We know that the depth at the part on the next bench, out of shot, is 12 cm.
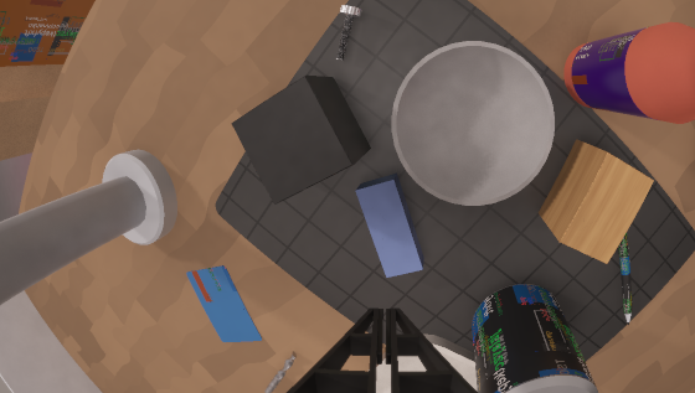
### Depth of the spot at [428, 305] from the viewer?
It's about 28 cm away.

